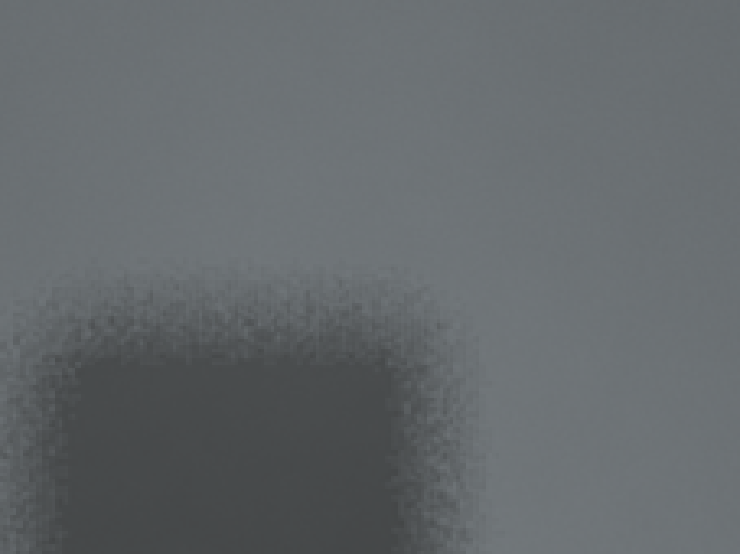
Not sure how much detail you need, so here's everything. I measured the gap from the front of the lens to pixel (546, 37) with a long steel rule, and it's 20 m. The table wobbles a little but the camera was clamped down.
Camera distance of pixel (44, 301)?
Around 18.2 cm.

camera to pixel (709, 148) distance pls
Around 19.3 cm.

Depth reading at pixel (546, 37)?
It looks closer to 19.7 cm, so I'd double-check that 20 m.

